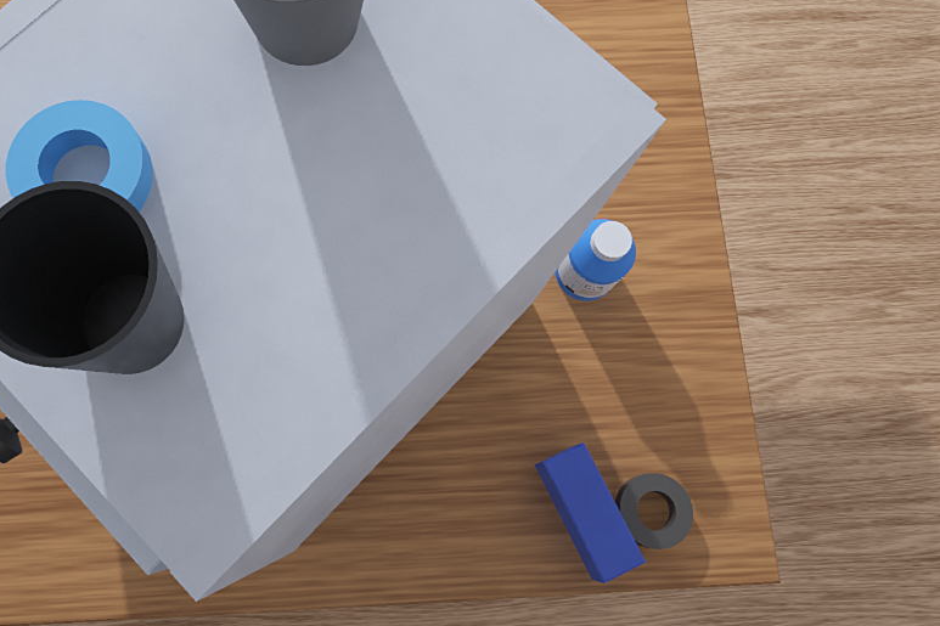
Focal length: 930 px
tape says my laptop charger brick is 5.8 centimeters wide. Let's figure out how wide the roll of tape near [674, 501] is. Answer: 5.6 centimeters
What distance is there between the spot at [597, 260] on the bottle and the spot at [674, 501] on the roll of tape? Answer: 21.1 centimeters
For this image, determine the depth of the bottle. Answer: 75.3 centimeters
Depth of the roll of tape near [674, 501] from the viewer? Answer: 77.2 centimeters
